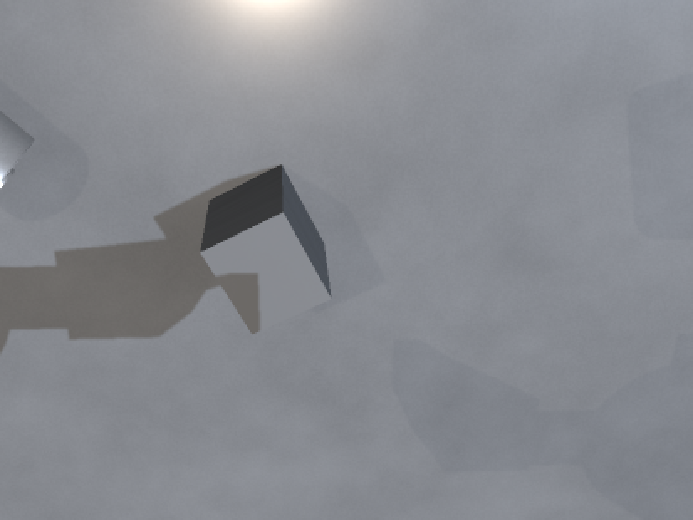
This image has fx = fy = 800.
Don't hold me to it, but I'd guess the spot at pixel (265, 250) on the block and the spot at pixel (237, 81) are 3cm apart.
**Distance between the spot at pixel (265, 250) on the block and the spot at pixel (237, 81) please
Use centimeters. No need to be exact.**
5cm.

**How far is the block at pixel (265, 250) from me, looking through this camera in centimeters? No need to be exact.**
22cm.

